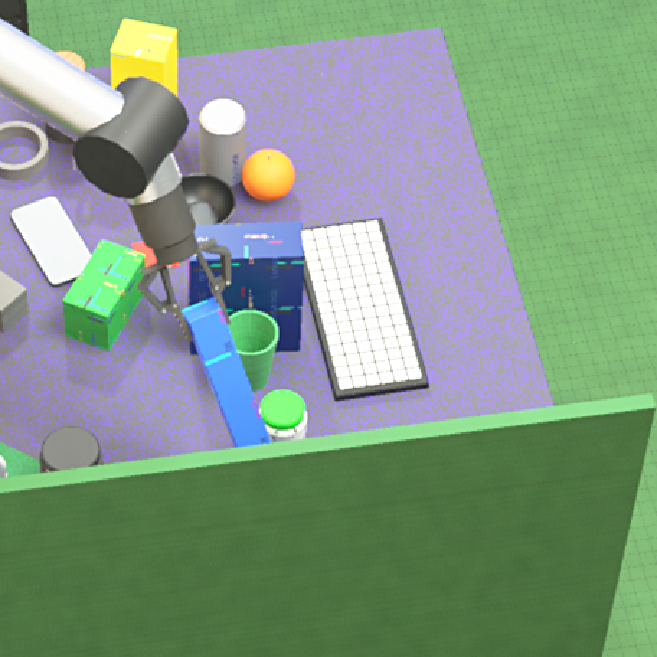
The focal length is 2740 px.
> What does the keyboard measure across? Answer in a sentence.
It's about 0.4 ft across.
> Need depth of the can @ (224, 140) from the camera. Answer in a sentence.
I'd estimate 12.6 ft.
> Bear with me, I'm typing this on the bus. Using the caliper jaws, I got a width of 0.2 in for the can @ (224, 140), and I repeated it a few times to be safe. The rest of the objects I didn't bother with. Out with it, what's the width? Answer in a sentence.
0.2 in can't be right. It looks like about 0.2 ft.
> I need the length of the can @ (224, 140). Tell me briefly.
About 0.4 ft, I think.
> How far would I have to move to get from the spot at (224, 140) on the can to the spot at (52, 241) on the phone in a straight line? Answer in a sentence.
I get 0.9 ft.
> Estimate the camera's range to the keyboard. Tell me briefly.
12.4 ft.
